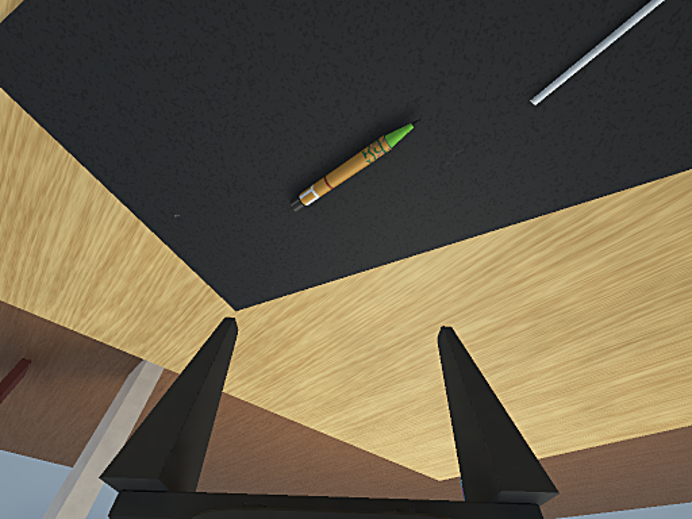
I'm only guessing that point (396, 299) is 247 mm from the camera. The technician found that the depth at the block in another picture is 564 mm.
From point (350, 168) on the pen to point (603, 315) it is 270 mm.
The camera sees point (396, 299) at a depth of 295 mm.
